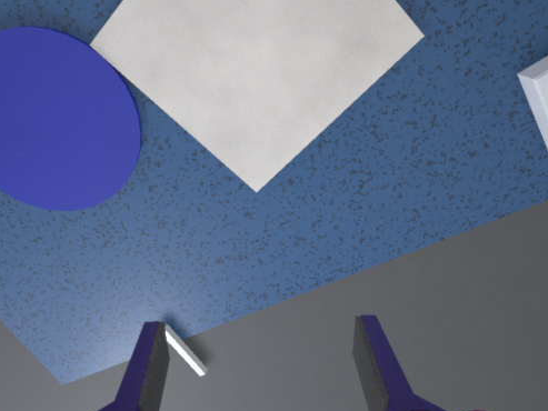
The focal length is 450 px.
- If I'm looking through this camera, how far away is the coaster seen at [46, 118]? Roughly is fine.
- About 8 inches.
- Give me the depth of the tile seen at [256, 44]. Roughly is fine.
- About 8 inches.
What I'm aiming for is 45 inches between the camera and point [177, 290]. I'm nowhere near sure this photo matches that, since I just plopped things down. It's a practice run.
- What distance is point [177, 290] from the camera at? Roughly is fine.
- About 10 inches.
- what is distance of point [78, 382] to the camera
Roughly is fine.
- About 12 inches.
